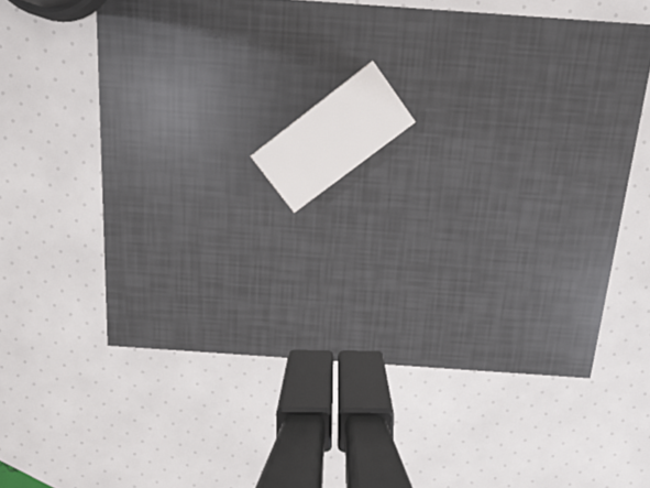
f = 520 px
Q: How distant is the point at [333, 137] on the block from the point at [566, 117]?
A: About 18.7 centimetres.
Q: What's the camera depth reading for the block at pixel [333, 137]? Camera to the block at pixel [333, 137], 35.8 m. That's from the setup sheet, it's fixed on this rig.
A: That 35.8 m doesn't fit this picture. I'd estimate 35.8 centimetres.
